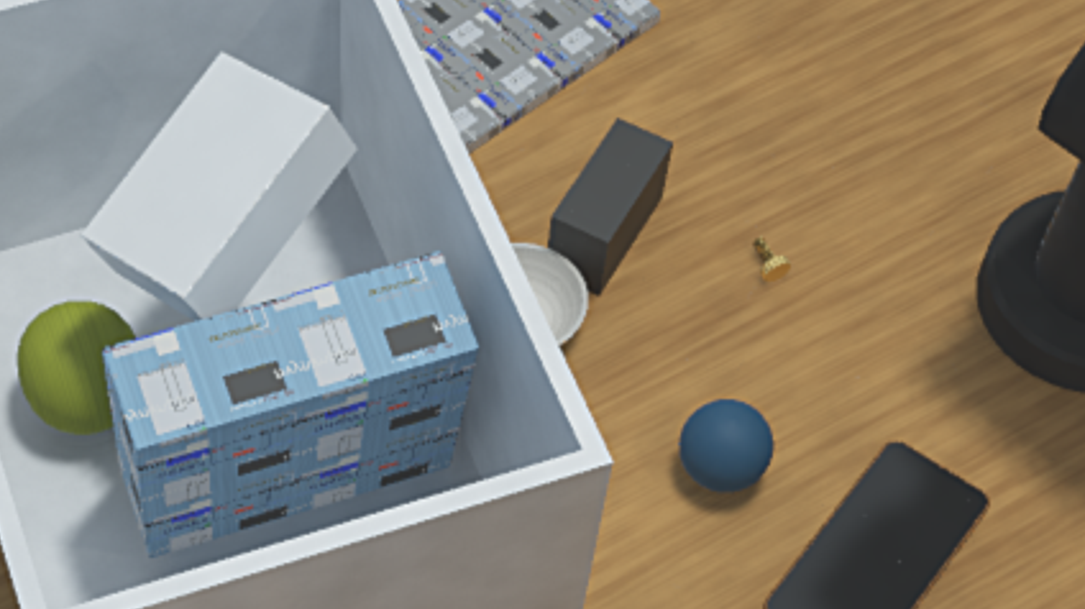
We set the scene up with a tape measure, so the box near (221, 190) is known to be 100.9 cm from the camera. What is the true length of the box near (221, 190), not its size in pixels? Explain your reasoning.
Distance = 100.9 cm (as stated)
Opposite edges: (144, 290), (295, 93)
Apparent size = √((295 - 144)² + (290 - 93)²) = 248 px
Focal length ≈ 2140 px
True size = distance · apparent size / focal length = 100.9 · 248 / 2140 = 11.7 cm
